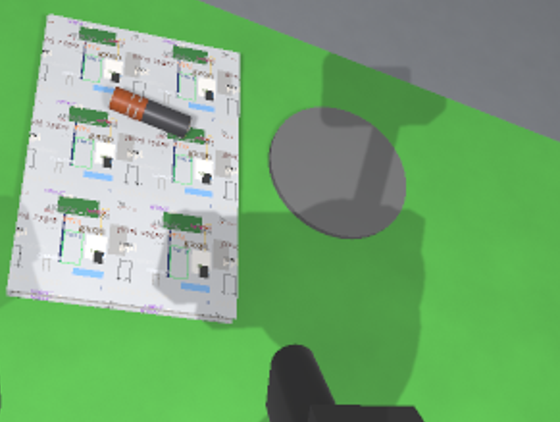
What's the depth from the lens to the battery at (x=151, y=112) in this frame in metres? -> approx. 0.386 meters
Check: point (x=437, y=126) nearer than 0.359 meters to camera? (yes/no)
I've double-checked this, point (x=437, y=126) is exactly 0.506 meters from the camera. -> no
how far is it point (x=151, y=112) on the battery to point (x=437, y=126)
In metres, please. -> approx. 0.224 meters
